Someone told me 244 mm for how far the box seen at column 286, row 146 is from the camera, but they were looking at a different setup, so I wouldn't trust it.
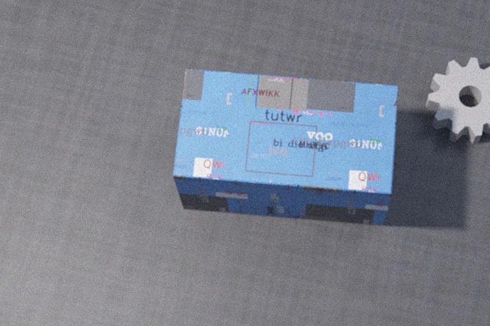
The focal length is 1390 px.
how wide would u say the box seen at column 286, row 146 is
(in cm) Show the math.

Depth ≈ 82.4 cm
Edges: (177, 138), (393, 155)
Size in pixels = sqrt((393 - 177)^2 + (155 - 138)^2) = 217 px
True size = depth * size in pixels / focal length = 82.4 * 217 / 1390 = 12.9 cm
